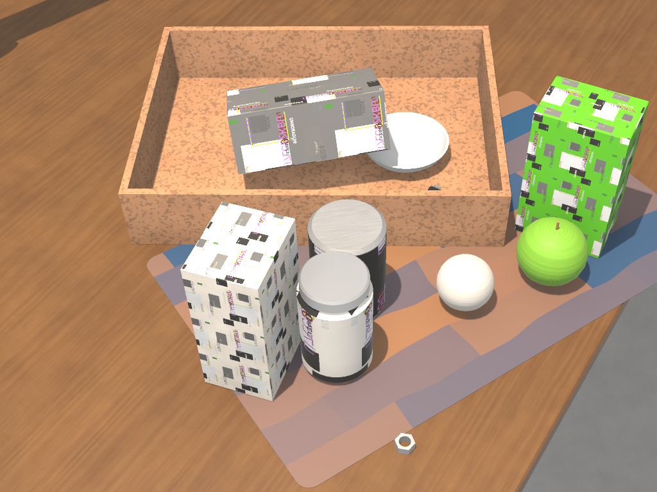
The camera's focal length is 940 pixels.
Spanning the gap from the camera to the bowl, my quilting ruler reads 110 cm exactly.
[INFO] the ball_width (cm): 5
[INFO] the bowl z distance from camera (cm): 110
